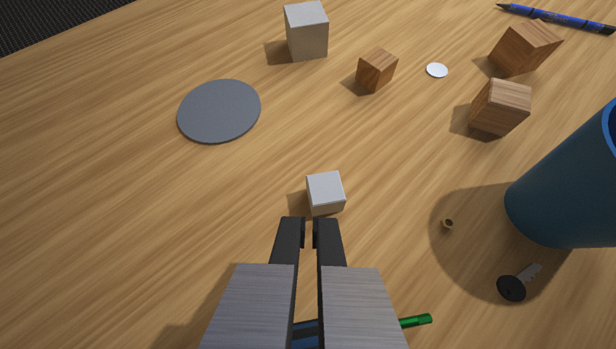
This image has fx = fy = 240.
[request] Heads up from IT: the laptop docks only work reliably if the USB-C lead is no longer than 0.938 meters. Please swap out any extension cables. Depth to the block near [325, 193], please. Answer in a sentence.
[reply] It's about 0.194 meters away.
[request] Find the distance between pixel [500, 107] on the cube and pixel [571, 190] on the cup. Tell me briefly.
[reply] Around 0.102 meters, point to point.
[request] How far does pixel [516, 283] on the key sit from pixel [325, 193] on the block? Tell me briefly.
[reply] Roughly 0.161 meters in a straight line.
